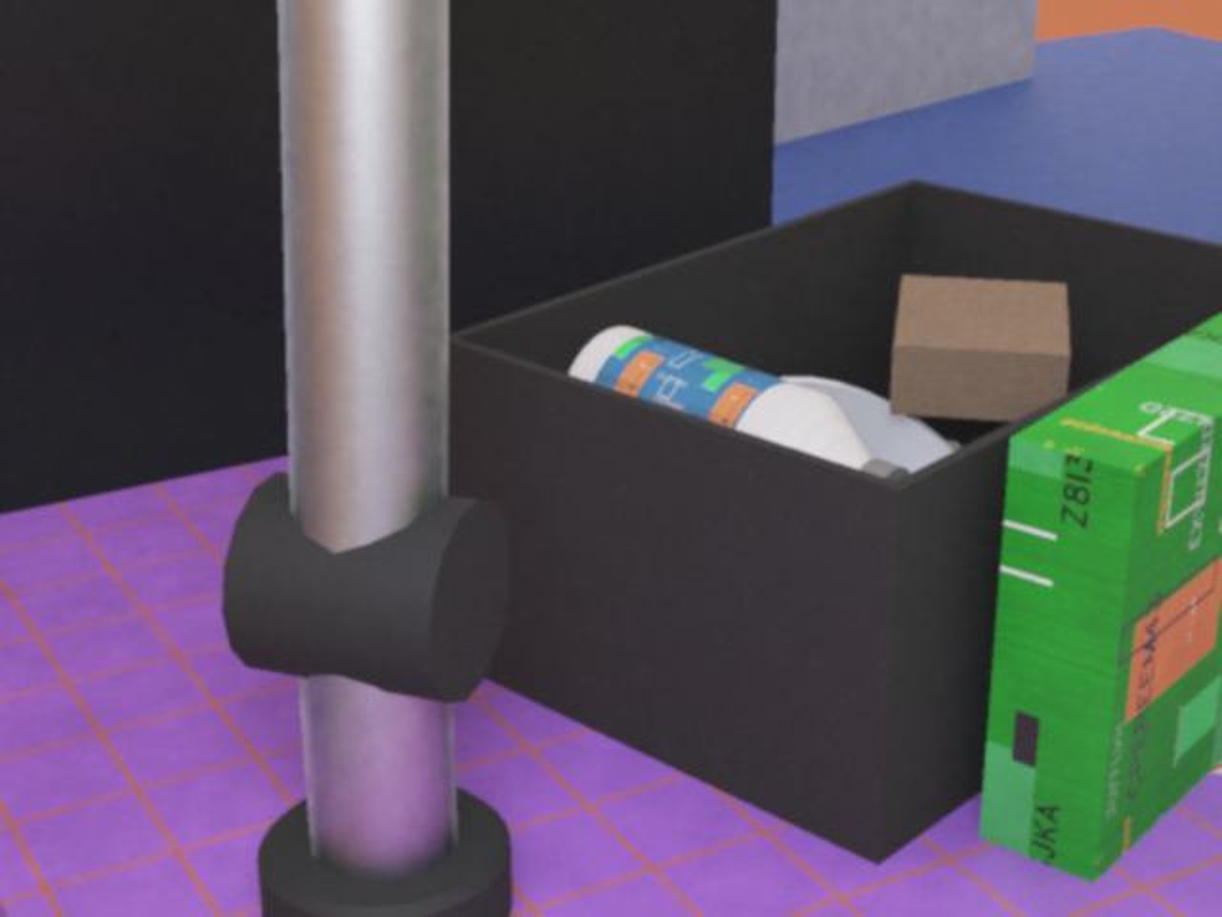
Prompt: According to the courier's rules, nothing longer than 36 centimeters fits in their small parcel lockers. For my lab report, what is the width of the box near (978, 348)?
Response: Around 8.4 centimeters across.

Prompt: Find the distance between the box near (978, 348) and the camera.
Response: Roughly 99.8 centimeters.

